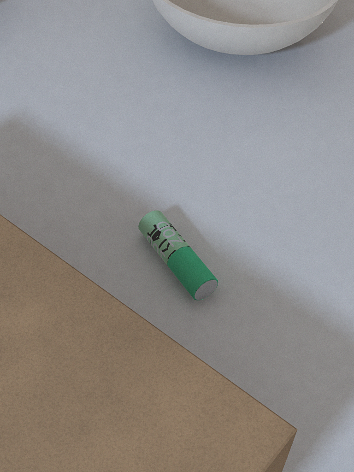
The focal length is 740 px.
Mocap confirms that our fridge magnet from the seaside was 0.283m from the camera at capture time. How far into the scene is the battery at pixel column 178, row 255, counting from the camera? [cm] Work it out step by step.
Real span: about 5.1 cm
Edges: (146, 215), (210, 294)
Span in the image = sqrt((210 - 146)^2 + (294 - 215)^2) = 102 px
Depth = focal length * real span / span in the image = 740 * 5.1 / 102 = 37.0 cm
